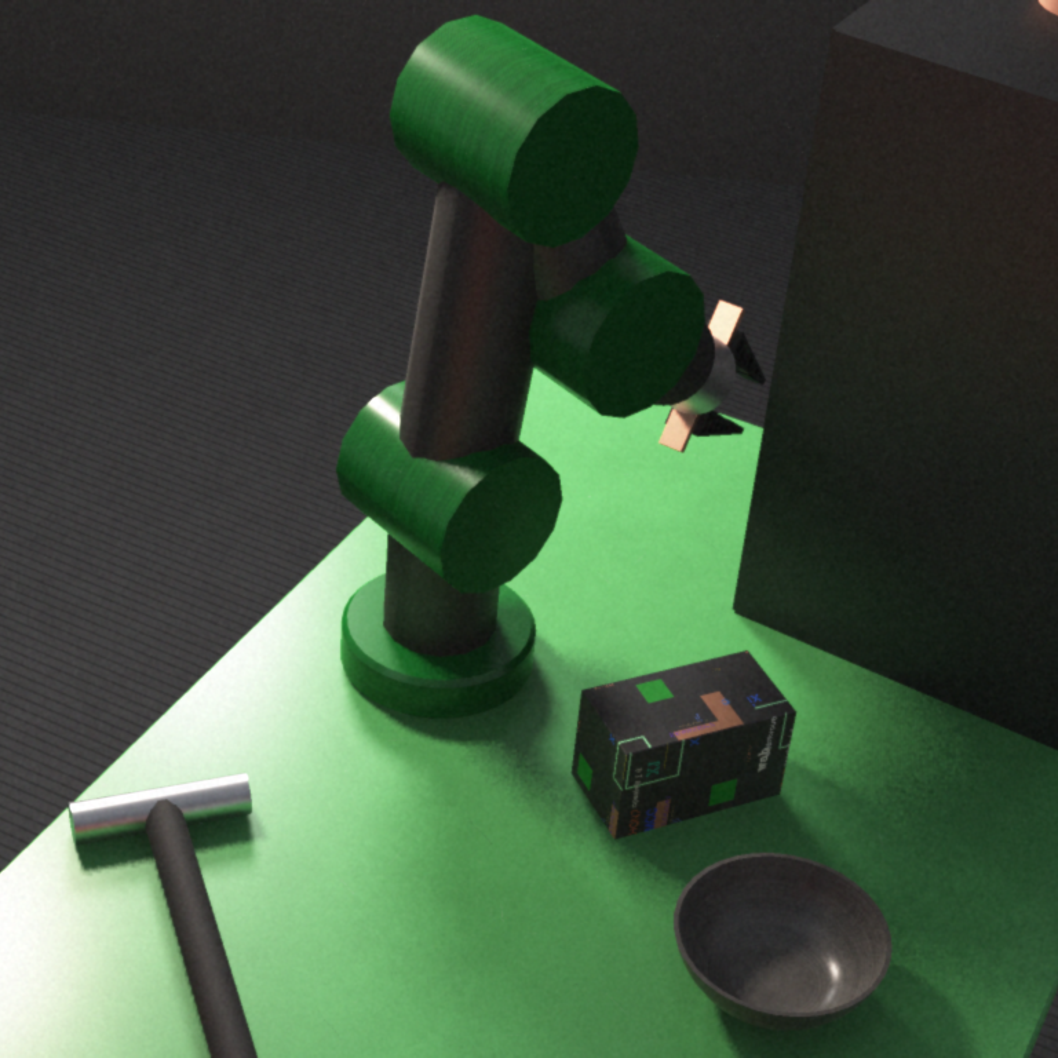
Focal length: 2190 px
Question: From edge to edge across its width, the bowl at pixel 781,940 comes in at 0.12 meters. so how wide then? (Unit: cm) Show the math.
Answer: True span = 12.0 cm, as given
So the width is 12.0 cm.
